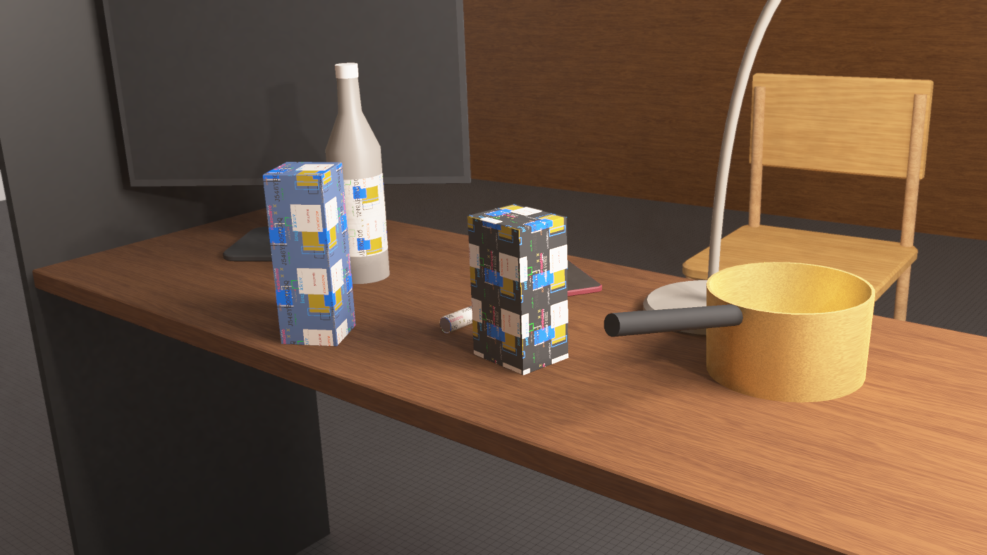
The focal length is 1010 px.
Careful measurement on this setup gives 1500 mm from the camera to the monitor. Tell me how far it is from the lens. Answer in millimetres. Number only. 1500
